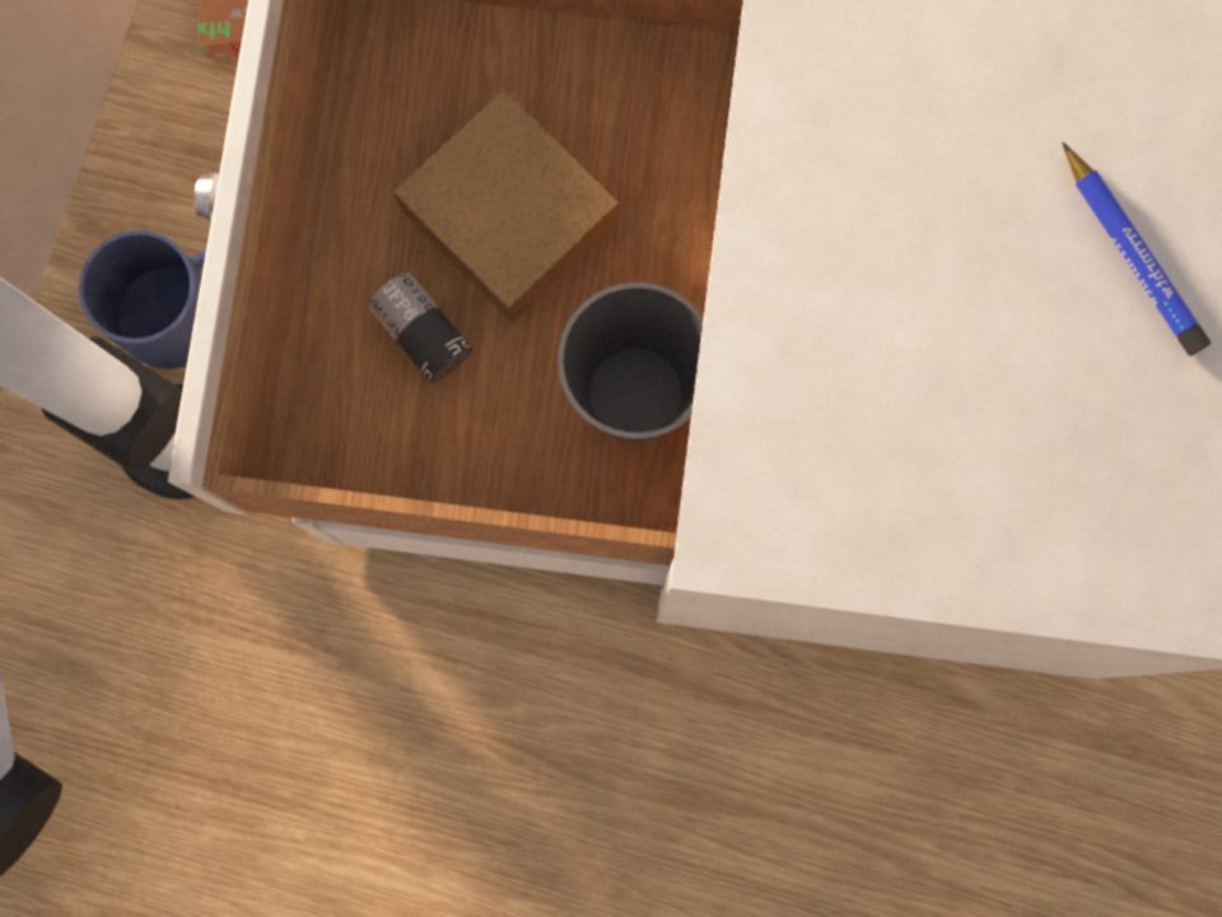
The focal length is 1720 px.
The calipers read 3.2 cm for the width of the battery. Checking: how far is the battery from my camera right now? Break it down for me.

True size ≈ 3.2 cm, as given
Edges: (398, 344), (439, 310)
Size in the image = √((439 − 398)² + (344 − 310)²) = 53 px
Depth = focal length × true size ÷ size in the image = 1720 × 3.2 ÷ 53 = 103.8 cm
